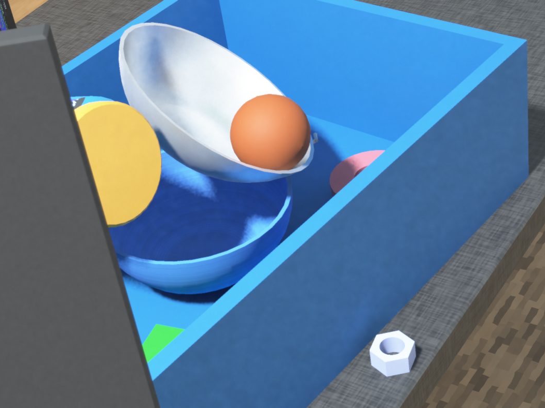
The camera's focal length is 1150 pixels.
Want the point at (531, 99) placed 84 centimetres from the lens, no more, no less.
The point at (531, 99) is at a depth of 97 centimetres.
